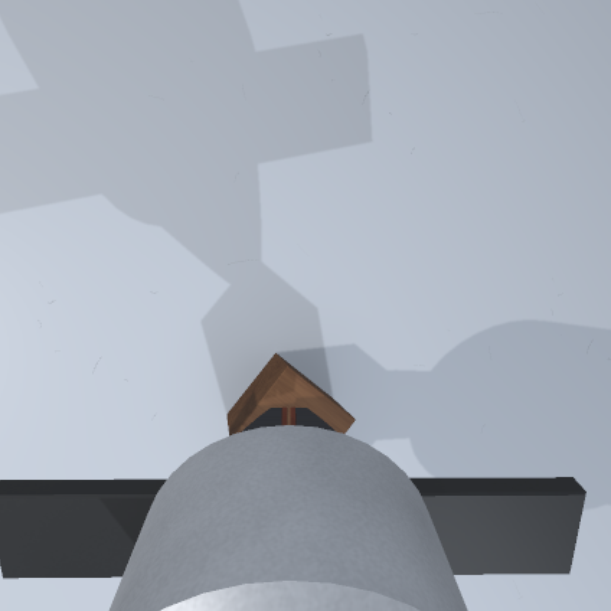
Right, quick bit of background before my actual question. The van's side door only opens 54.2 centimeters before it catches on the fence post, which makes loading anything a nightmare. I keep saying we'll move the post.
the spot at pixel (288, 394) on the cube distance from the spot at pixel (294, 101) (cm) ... 11.8
